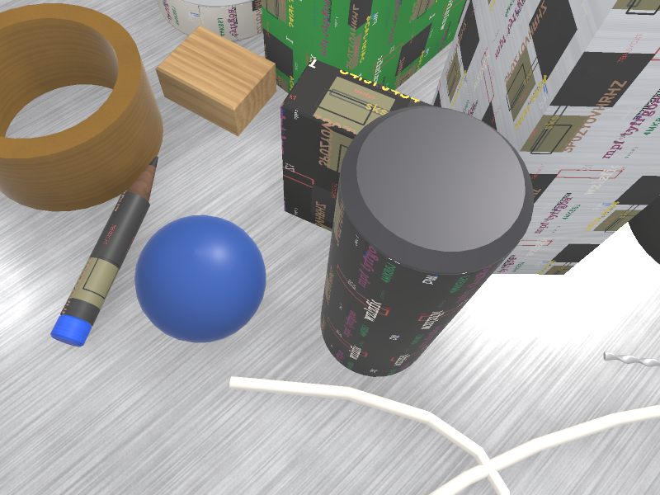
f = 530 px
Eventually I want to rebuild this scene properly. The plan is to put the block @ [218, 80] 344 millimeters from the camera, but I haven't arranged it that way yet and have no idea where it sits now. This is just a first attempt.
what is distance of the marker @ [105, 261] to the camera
250 millimeters
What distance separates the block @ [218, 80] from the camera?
288 millimeters
